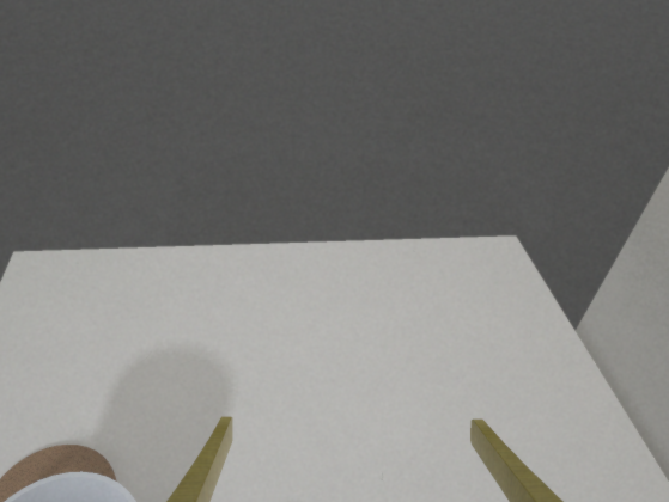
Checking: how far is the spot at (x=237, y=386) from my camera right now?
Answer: 18.7 inches
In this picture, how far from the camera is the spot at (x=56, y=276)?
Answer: 22 inches
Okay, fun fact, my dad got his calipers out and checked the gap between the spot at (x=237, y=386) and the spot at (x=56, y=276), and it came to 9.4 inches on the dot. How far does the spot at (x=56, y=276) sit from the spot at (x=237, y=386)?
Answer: 9.4 inches
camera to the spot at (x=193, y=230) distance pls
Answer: 67 inches
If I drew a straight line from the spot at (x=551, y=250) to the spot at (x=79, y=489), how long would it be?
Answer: 66.8 inches
